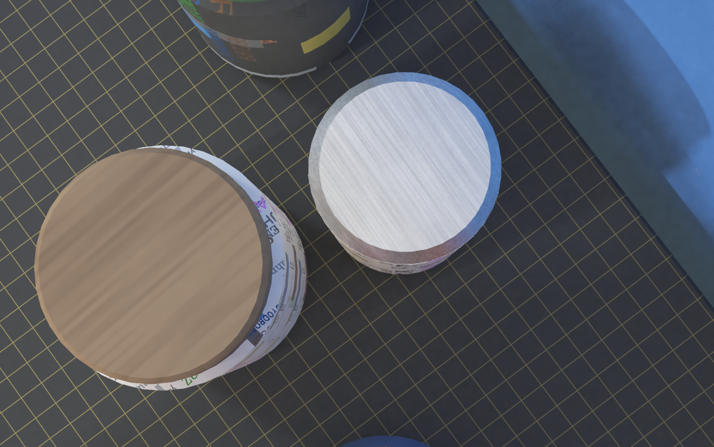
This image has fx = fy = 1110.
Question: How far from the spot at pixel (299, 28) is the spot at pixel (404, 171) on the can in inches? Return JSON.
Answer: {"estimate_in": 3.2}

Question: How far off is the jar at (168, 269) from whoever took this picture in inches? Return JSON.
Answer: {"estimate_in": 14.2}

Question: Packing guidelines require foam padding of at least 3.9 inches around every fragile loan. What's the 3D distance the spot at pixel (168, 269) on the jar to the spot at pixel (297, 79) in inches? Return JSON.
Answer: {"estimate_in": 6.5}

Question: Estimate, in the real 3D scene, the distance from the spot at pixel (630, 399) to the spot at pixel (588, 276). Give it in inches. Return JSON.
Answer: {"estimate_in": 2.2}

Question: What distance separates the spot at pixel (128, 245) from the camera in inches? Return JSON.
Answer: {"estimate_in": 14.2}

